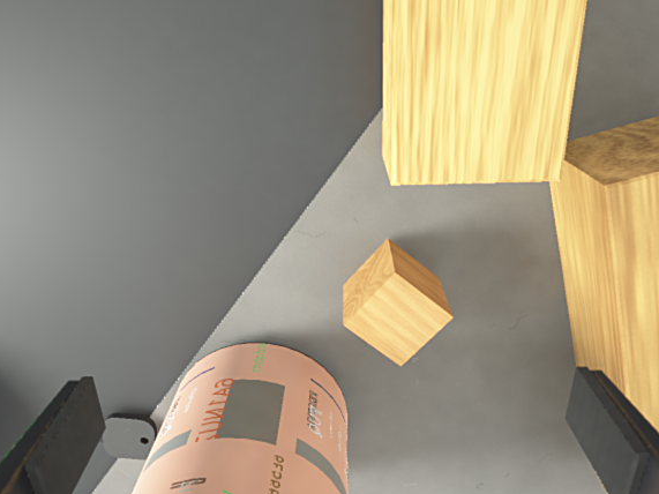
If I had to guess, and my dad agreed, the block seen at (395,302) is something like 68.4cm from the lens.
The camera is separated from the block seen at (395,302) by 17.6cm.
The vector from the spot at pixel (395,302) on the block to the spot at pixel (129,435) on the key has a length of 14.3cm.
